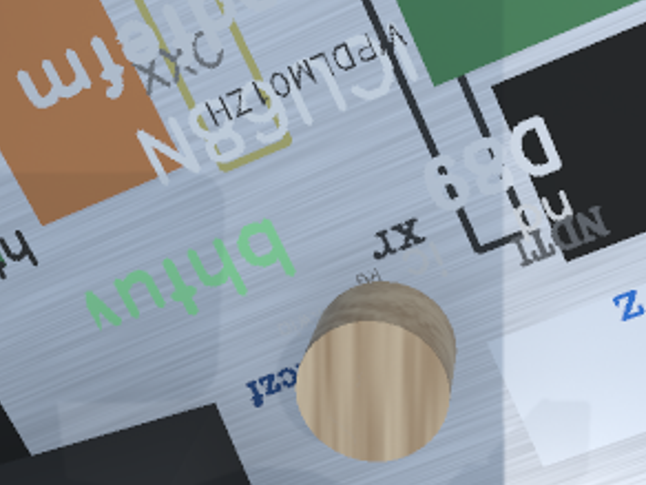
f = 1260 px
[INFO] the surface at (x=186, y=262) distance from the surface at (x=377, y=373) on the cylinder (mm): 47
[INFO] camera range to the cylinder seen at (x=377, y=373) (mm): 230
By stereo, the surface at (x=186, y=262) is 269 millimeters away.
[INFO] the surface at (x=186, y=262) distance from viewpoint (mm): 269
